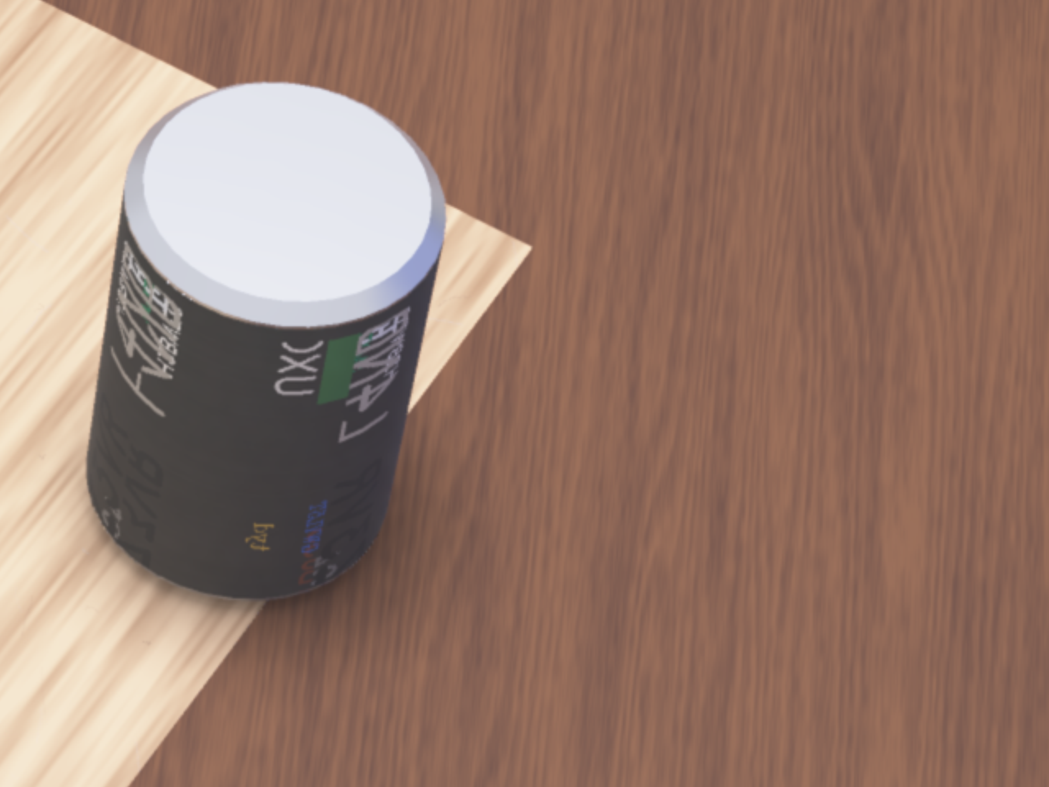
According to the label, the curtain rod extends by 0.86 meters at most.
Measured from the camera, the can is 1.194 meters away.
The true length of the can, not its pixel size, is 0.126 meters.
